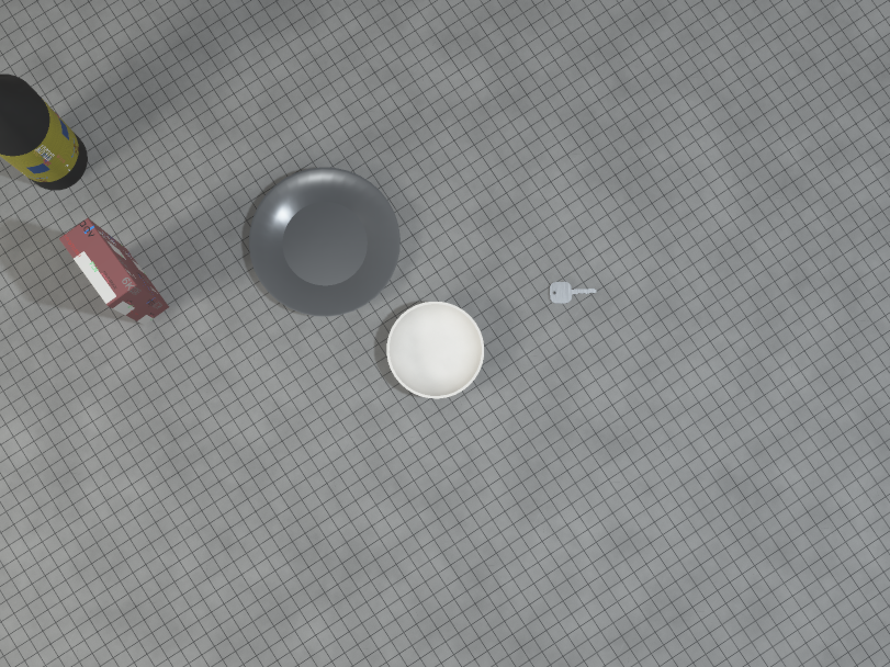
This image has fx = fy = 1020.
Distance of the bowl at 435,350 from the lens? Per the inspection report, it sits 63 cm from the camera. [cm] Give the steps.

Distance ≈ 63.0 cm (from the question)
No estimate is needed, so the answer is 63.0 cm.
